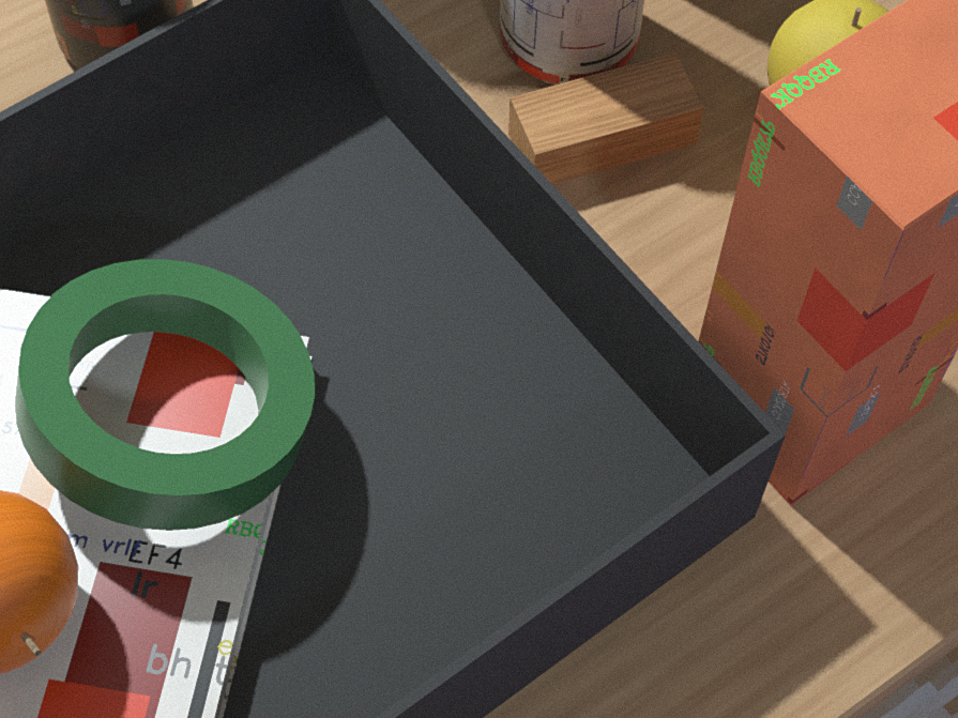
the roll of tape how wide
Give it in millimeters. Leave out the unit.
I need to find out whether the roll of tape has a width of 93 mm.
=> 110
